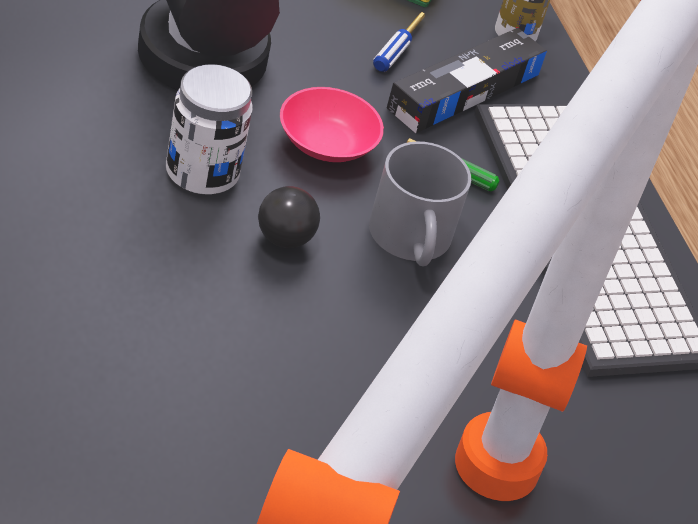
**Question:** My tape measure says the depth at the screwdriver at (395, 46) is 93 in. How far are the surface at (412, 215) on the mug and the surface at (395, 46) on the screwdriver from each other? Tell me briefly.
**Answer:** It comes to 16.2 in.

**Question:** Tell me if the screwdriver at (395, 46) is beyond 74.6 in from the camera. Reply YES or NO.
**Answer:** YES

